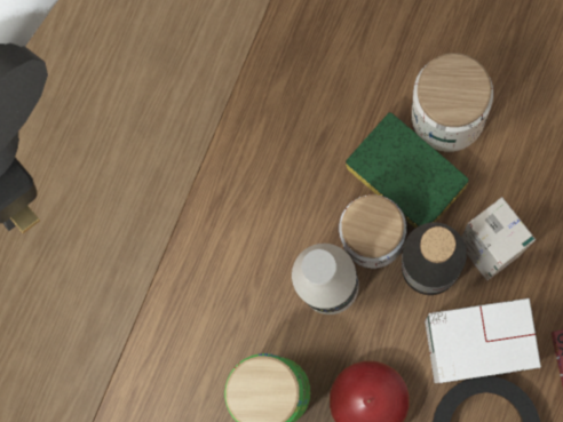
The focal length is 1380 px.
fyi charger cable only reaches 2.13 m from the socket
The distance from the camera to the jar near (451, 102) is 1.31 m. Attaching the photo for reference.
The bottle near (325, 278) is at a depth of 1.21 m.
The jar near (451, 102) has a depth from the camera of 1.31 m.
